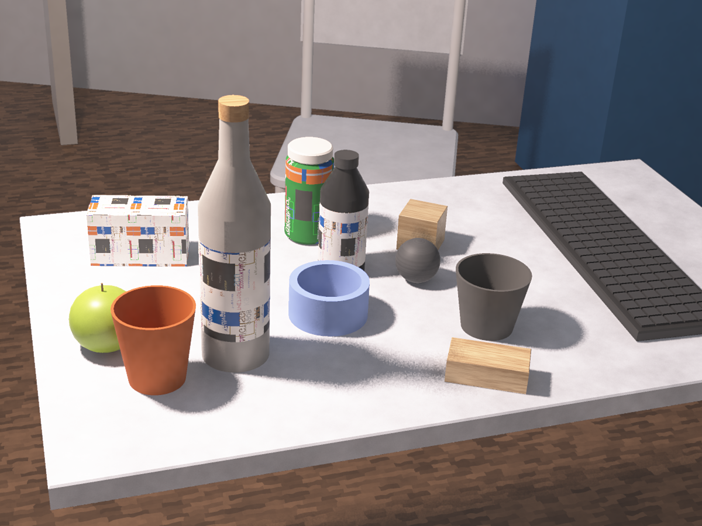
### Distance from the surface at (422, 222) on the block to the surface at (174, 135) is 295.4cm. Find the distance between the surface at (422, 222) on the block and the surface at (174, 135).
It's 295.4cm.

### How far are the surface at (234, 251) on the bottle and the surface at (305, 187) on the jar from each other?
It comes to 34.4cm.

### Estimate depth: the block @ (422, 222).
Depth: 158.6cm.

